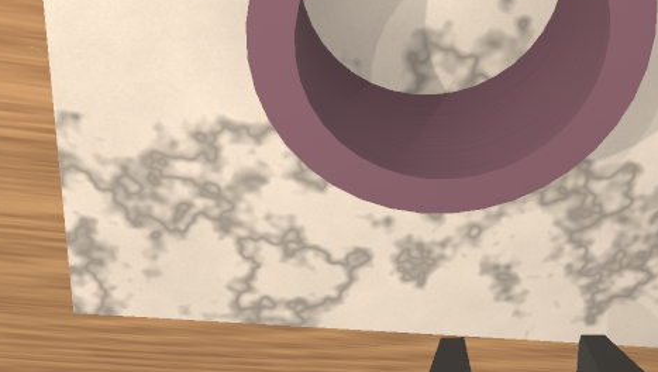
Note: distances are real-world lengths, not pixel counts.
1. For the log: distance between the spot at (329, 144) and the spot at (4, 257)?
142 mm
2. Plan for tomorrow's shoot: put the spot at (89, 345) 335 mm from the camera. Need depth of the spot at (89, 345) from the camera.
325 mm
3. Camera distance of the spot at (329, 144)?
219 mm
